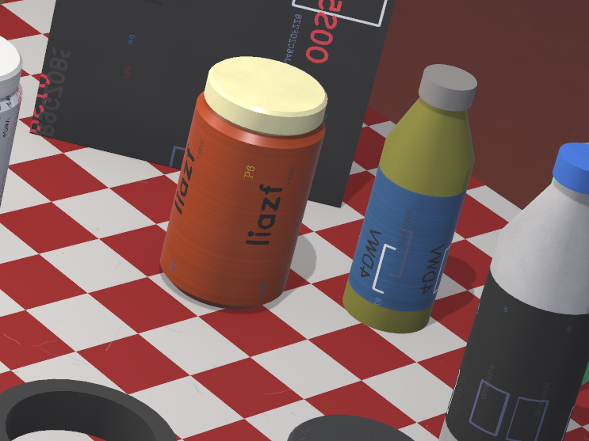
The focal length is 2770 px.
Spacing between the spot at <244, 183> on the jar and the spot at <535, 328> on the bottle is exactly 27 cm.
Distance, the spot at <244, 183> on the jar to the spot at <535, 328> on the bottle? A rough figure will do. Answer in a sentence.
A string stretched from the spot at <244, 183> on the jar to the spot at <535, 328> on the bottle would measure 27 cm.

